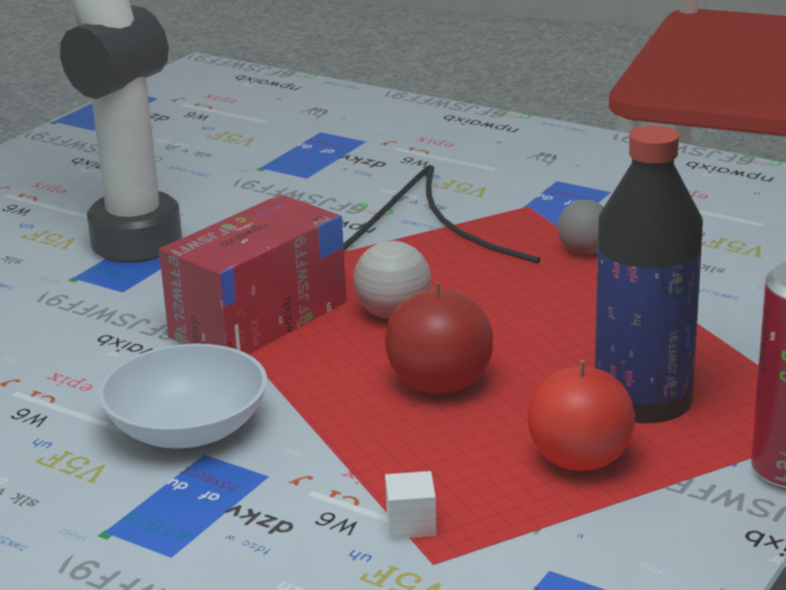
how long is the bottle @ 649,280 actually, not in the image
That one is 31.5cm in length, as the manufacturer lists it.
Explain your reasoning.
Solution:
Physical span ≈ 31.5 cm (as stated)
There's nothing to calculate: the length is 31.5 cm.
